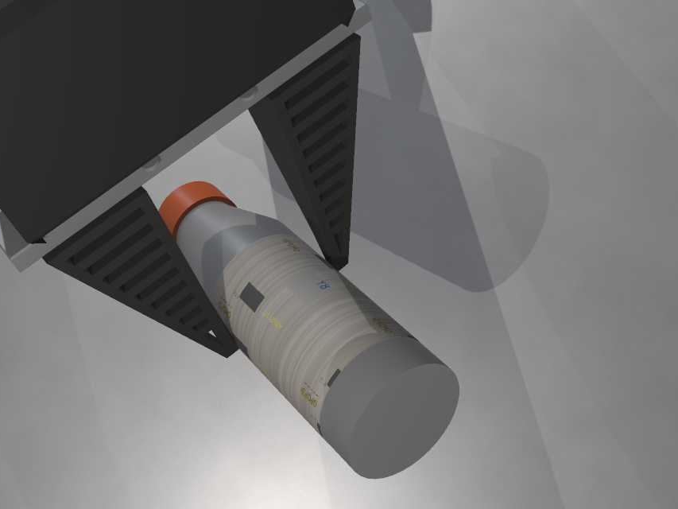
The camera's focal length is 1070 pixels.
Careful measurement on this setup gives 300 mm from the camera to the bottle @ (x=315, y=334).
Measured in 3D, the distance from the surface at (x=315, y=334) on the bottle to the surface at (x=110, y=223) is 68 mm.
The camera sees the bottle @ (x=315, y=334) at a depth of 300 mm.
